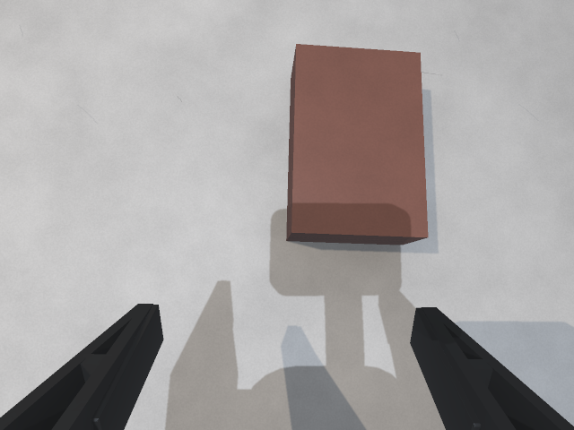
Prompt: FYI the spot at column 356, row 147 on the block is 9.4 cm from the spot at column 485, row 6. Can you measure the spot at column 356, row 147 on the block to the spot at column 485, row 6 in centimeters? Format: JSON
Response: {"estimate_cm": 9.4}

